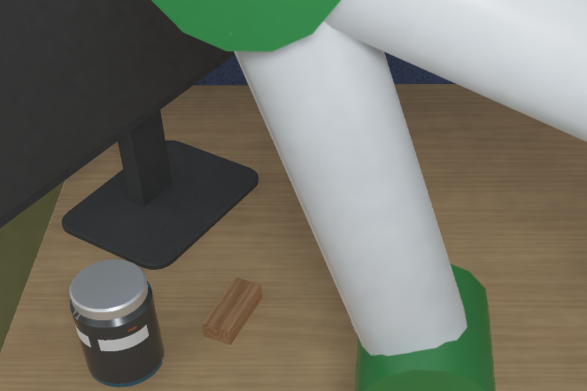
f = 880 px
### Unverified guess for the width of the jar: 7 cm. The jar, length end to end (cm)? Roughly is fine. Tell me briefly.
Roughly 13 cm.

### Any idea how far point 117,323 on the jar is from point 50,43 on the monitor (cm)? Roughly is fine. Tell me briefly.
I get 28 cm.

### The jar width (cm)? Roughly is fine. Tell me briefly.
My estimate is 8 cm.

